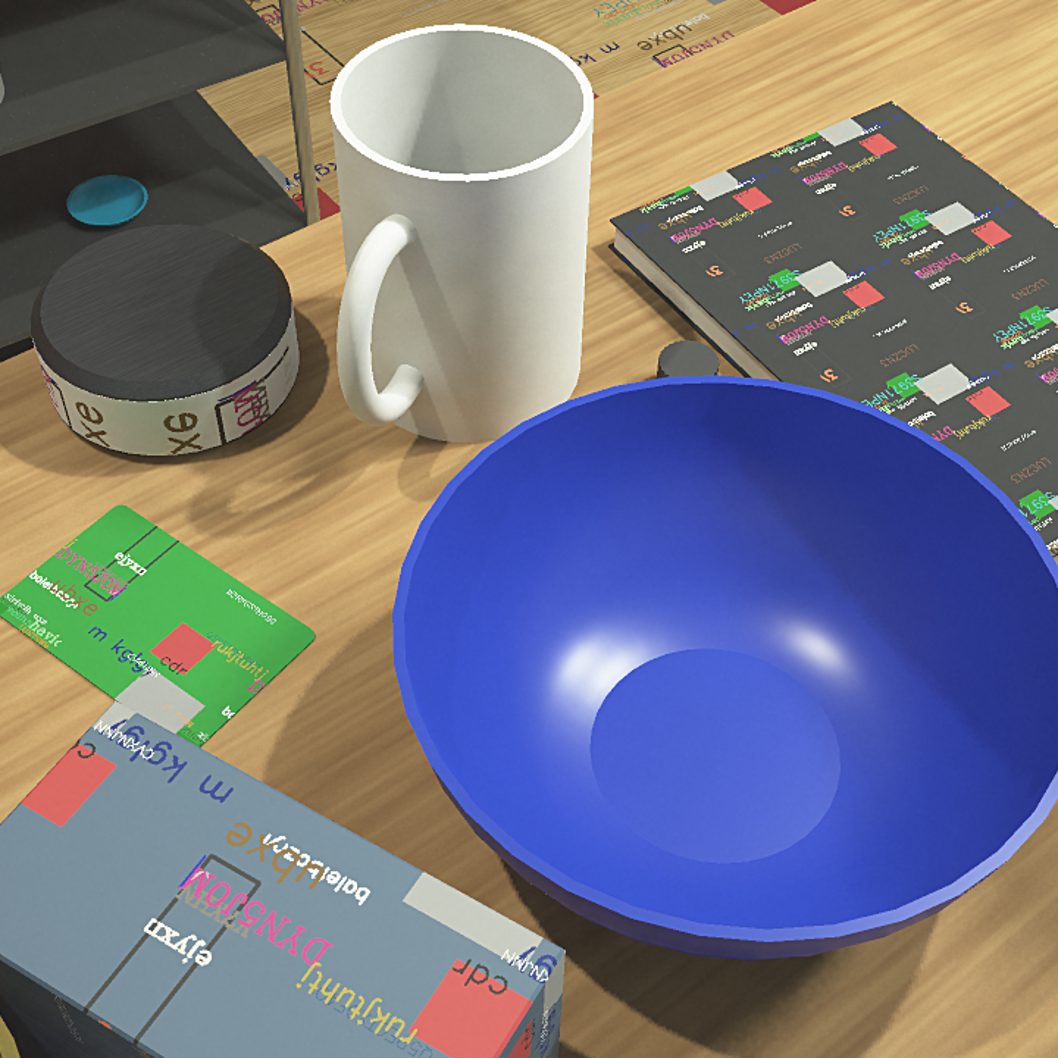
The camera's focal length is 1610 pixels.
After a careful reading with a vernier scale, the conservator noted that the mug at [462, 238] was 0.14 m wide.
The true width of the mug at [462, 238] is 0.14 m.
